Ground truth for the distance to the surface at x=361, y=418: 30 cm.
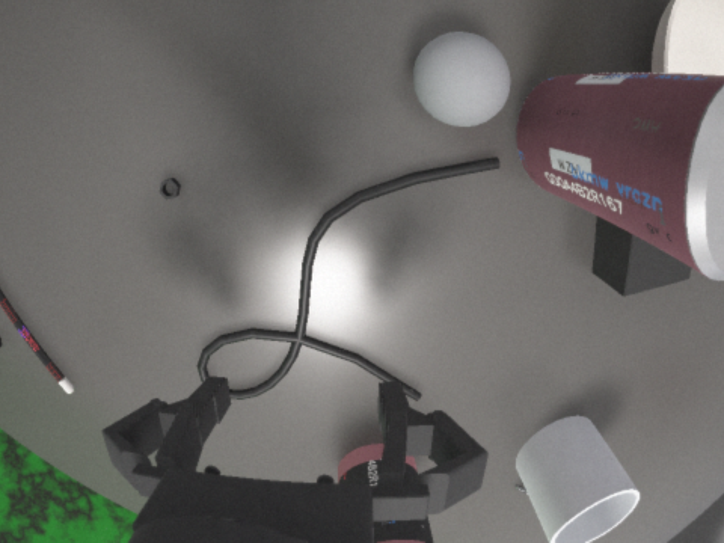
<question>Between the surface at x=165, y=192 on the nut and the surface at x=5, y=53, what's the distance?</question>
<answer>I get 17.1 cm.</answer>
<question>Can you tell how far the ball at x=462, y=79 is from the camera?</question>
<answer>16.2 cm.</answer>
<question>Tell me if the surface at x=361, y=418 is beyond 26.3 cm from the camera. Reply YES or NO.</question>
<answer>YES</answer>
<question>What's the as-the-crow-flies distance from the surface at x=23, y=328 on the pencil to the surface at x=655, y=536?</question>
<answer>I get 108.6 cm.</answer>
